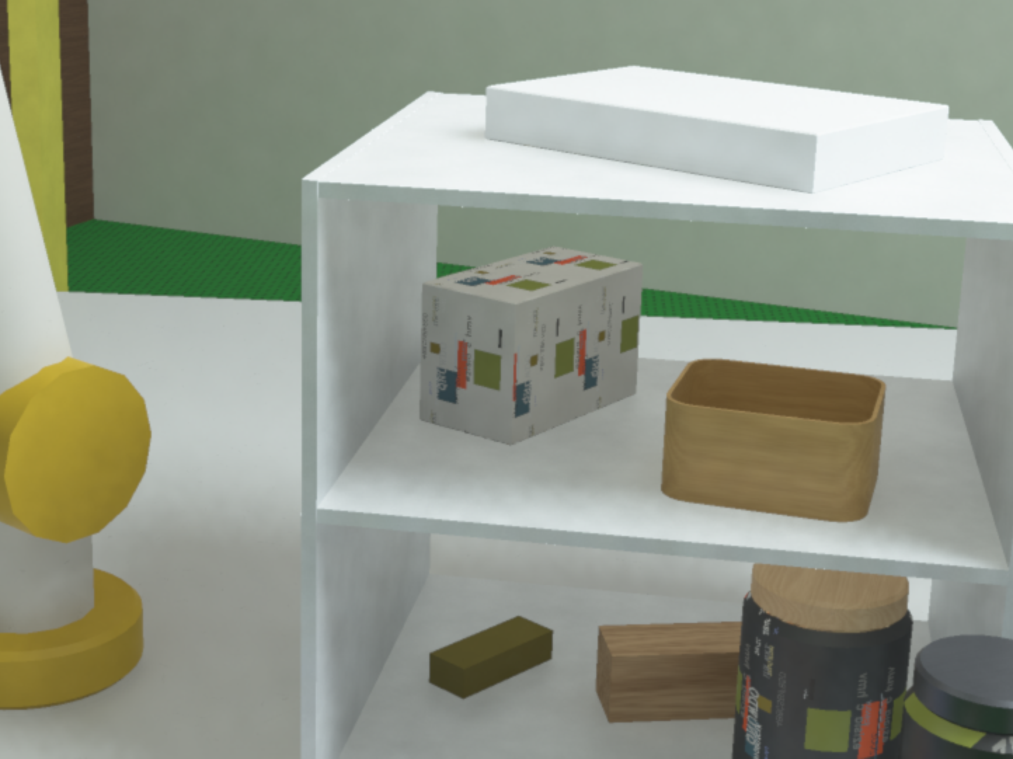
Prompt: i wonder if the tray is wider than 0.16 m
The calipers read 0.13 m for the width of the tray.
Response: no

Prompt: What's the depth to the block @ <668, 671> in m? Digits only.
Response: 1.245

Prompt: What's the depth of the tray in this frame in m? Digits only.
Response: 1.083

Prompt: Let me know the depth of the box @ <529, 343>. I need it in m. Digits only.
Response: 1.196

